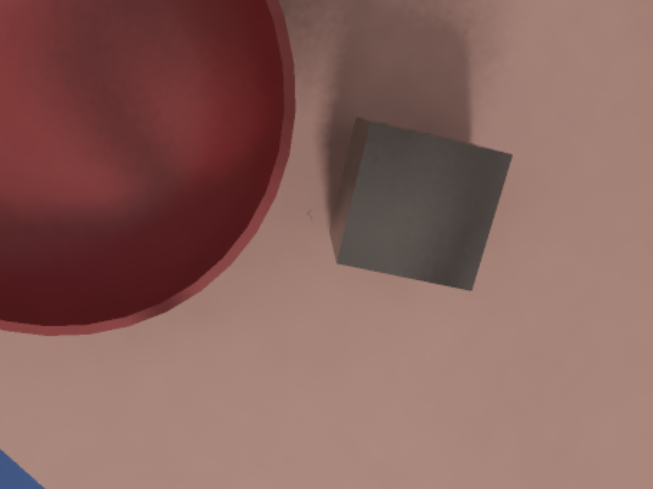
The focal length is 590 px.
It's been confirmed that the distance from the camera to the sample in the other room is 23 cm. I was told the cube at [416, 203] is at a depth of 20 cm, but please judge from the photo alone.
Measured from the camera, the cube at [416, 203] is 16 cm away.
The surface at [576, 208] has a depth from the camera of 21 cm.
